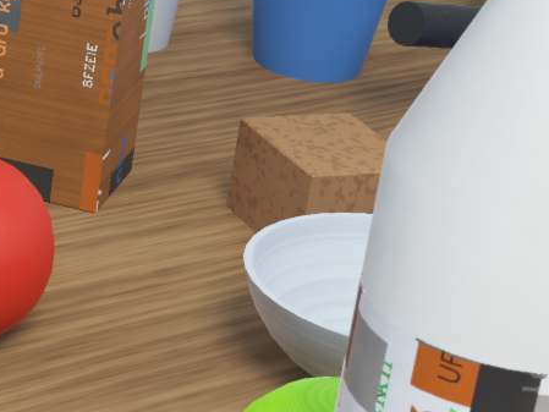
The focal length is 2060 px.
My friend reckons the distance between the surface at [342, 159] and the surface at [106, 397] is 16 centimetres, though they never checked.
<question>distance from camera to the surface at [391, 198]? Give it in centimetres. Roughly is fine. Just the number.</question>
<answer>50</answer>
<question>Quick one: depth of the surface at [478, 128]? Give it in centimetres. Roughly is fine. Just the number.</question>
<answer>48</answer>
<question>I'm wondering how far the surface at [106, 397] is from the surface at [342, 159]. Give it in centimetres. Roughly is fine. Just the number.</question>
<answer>19</answer>
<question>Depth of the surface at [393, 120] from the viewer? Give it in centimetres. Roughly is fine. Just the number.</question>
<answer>108</answer>
